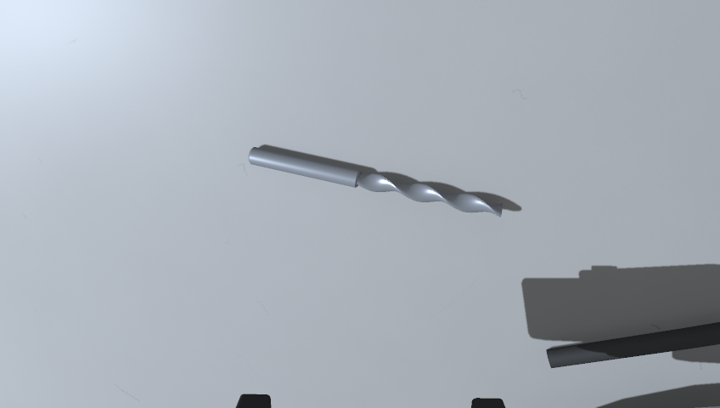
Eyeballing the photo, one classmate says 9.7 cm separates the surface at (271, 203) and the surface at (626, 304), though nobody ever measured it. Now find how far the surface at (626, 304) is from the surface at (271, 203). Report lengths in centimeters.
roughly 11.9 cm

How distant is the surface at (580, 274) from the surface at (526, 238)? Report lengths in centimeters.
roughly 2.1 cm

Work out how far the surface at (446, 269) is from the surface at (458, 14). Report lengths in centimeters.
roughly 8 cm

